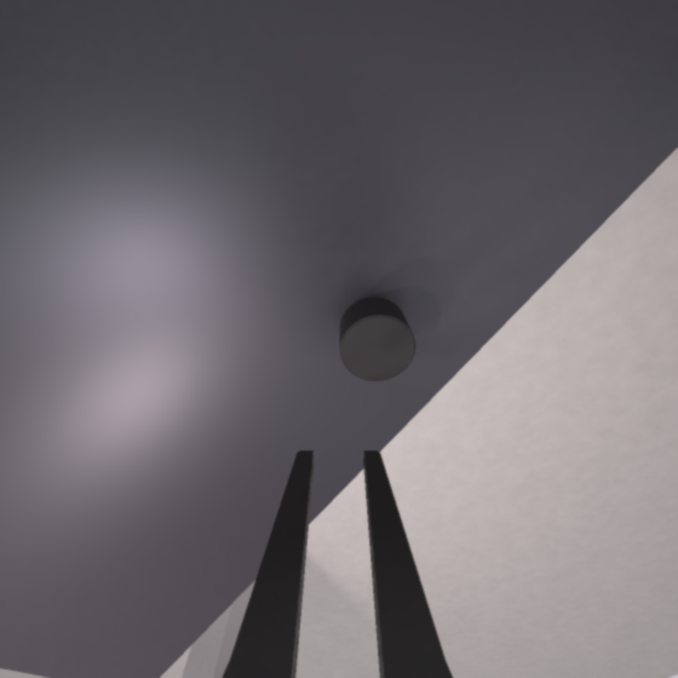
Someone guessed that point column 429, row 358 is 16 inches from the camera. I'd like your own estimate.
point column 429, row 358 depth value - 6.8 inches
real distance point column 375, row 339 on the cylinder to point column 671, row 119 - 5.7 inches
